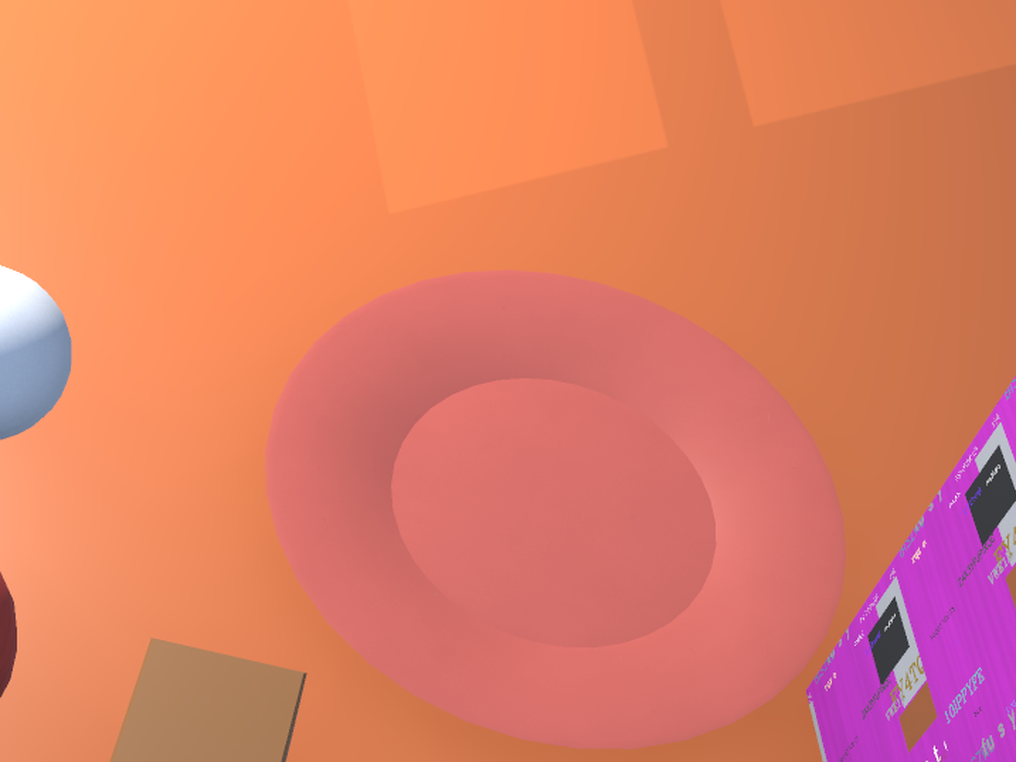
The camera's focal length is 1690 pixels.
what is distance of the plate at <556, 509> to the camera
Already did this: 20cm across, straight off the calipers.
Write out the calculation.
Real span = 20.0 cm (as stated)
Endpoints: (272, 415), (838, 604)
Span in pixels = sqrt((838 - 272)**2 + (604 - 415)**2) = 597 px
Distance from the camera = focal length * real span / span in pixels = 1690 * 20.0 / 597 = 56.6 cm
